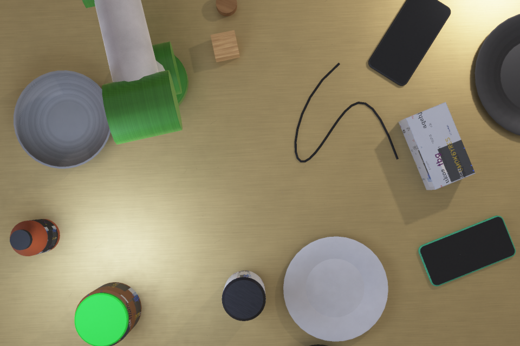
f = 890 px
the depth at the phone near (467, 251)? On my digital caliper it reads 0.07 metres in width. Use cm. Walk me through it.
Actual size: about 7.0 cm, as given
Opposite edges: (458, 230), (475, 270)
Apparent size = sqrt((475 - 458)^2 + (270 - 230)^2) = 43 px
Distance from the camera = focal length * actual size / apparent size = 890 * 7.0 / 43 = 144.9 cm
